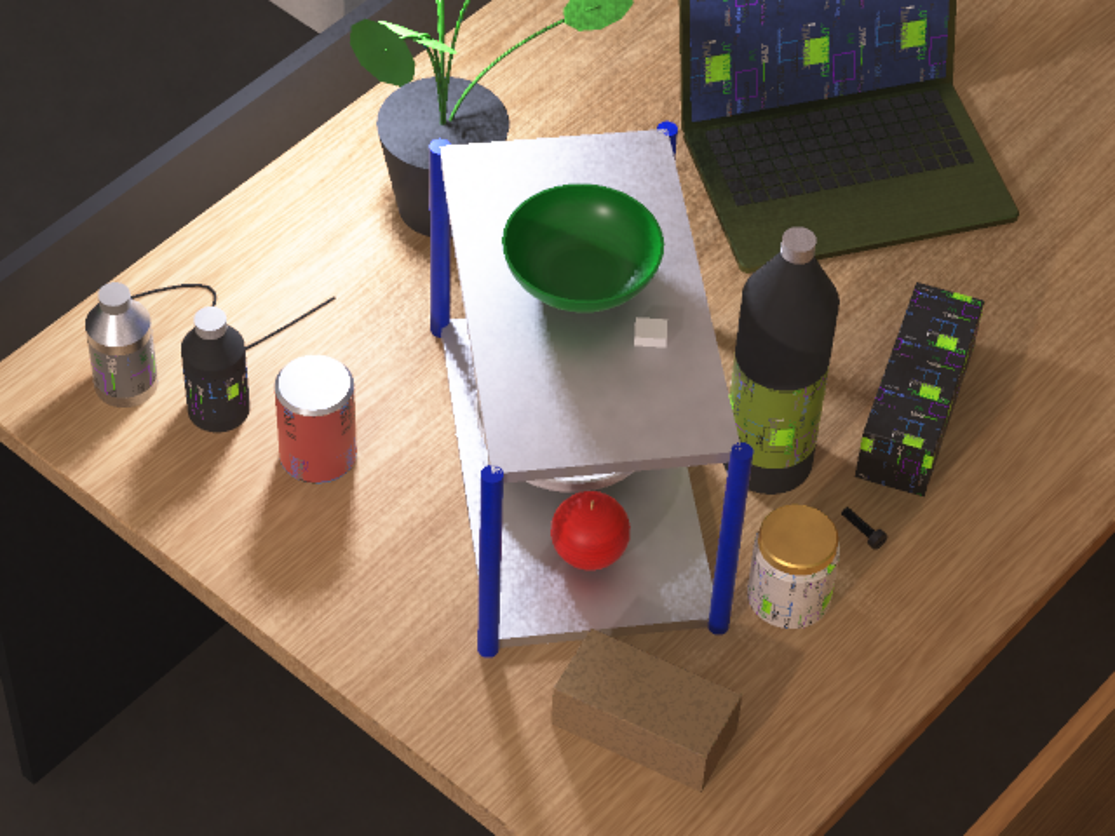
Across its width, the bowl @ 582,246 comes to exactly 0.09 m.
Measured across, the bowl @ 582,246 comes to 0.09 m.
